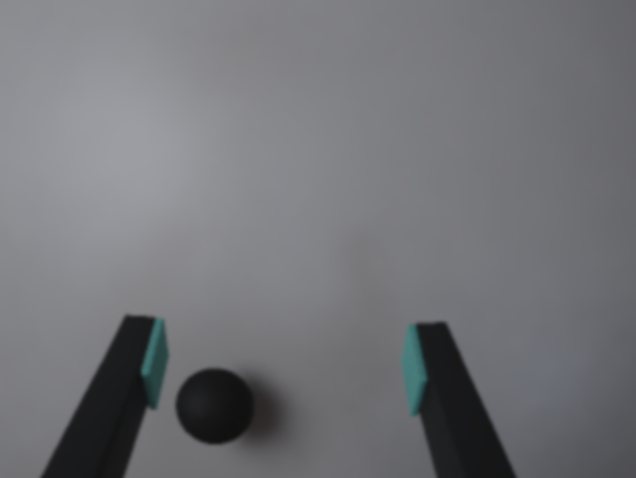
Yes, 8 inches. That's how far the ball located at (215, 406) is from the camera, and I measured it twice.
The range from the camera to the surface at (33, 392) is 10 inches.
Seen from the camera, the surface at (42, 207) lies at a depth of 10 inches.
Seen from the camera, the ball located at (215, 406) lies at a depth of 8 inches.
